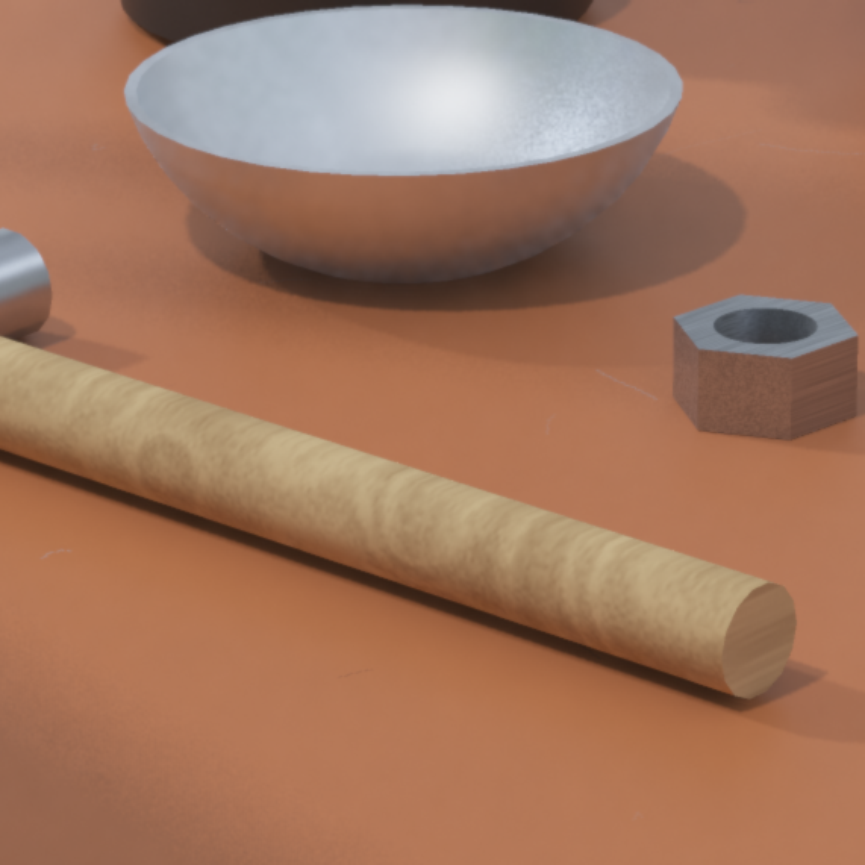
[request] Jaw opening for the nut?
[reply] 0.043 meters.
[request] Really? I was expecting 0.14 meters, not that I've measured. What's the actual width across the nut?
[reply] 0.043 meters.
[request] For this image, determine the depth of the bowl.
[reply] 1.438 meters.
